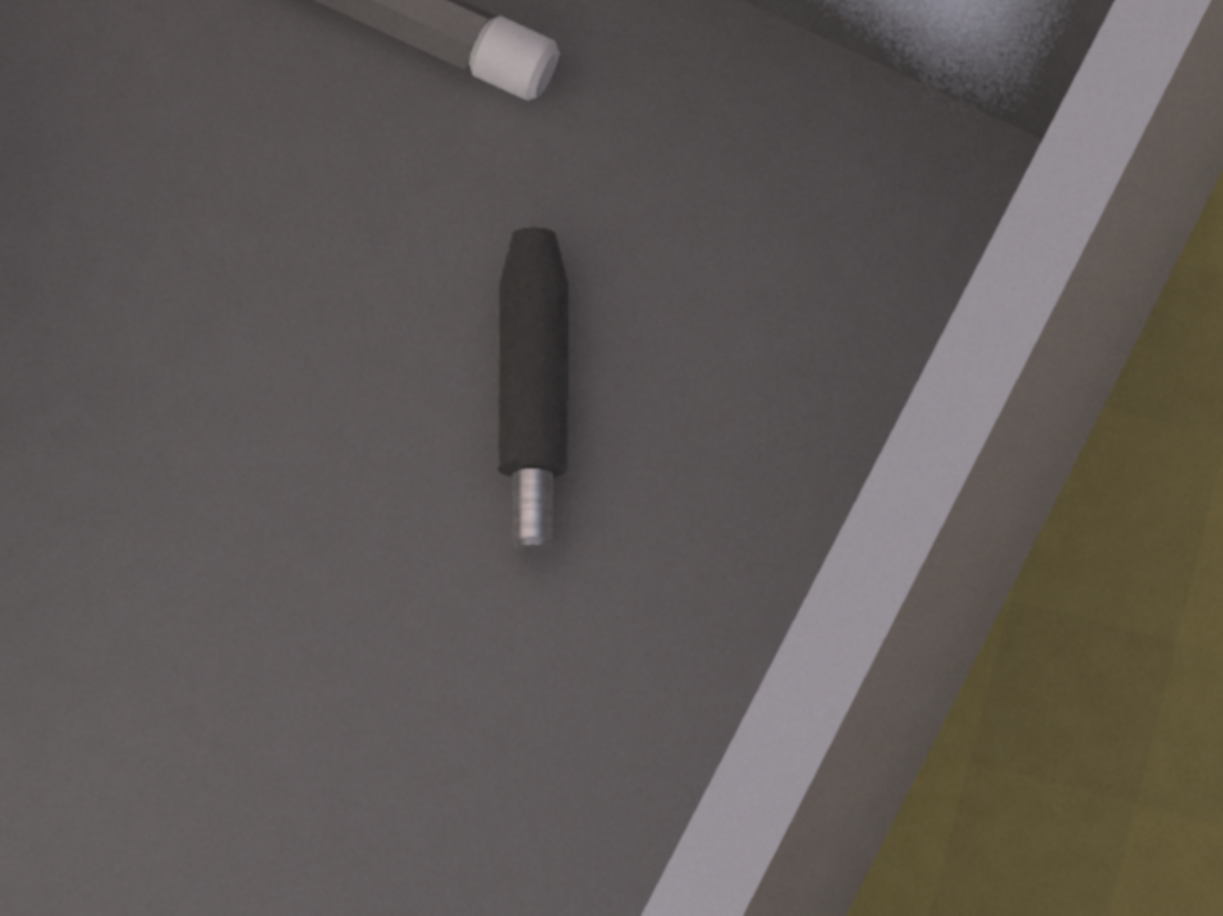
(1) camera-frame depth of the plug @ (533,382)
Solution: That's 68.8 cm.
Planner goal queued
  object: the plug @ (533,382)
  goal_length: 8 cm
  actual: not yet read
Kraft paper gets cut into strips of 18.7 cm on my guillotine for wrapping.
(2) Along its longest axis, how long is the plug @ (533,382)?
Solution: Probably 4.5 cm.
